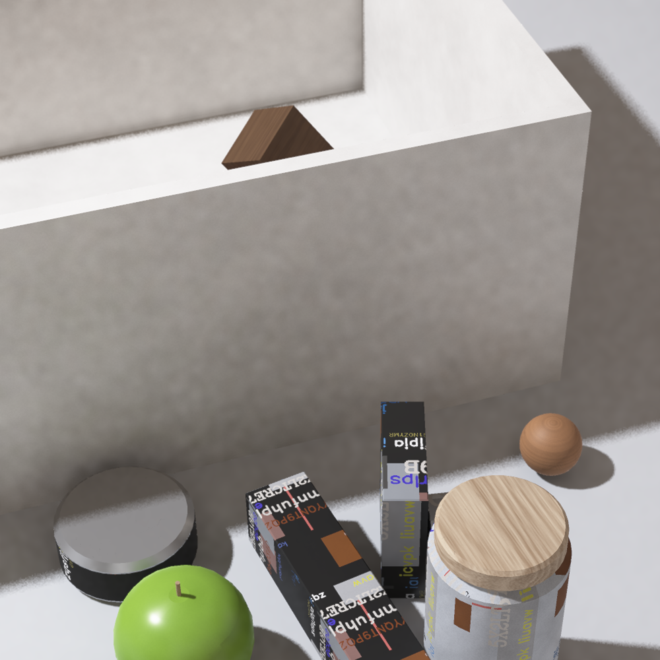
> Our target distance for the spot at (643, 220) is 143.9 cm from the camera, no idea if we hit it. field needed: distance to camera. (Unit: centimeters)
Roughly 119.6 cm
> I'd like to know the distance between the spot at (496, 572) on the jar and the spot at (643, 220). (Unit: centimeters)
Roughly 50.5 cm
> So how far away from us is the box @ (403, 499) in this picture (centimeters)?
Roughly 86.6 cm
